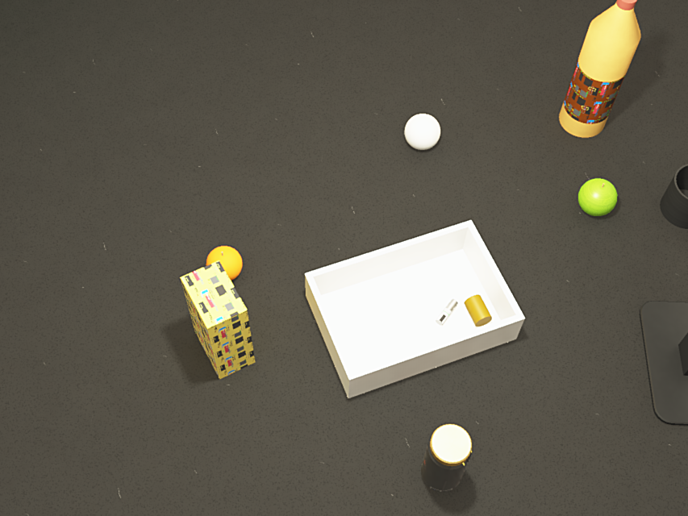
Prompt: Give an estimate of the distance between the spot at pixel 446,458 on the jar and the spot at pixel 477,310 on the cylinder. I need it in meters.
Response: ~0.31 m

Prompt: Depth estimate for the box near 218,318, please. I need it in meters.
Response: ~1.3 m

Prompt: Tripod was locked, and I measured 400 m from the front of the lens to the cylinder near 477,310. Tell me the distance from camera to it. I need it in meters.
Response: 400 m can't be right. It looks like about 1.49 m.

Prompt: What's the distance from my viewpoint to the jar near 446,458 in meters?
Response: ~1.25 m

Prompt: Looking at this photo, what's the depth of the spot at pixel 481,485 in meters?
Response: ~1.37 m

